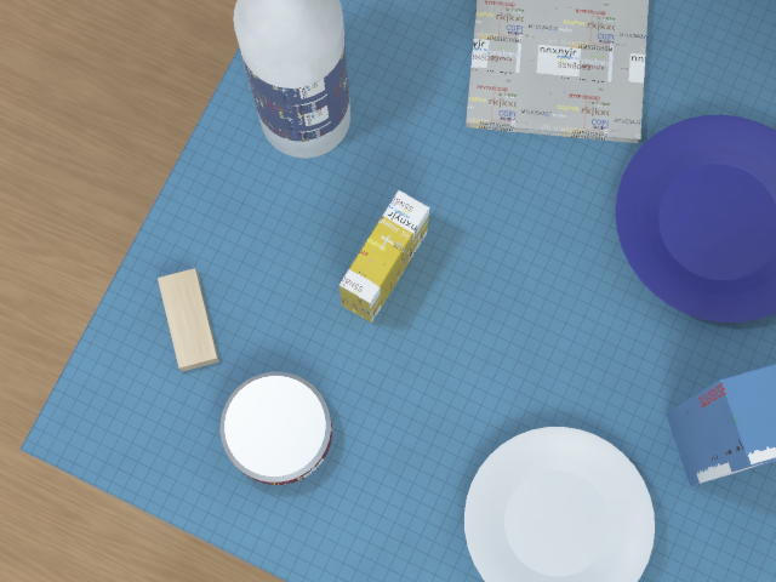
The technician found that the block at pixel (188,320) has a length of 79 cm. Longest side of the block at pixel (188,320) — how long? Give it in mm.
Roughly 79 millimeters. The 79 cm figure must have the wrong number or unit.
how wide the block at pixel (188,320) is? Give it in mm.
31 millimeters or so.
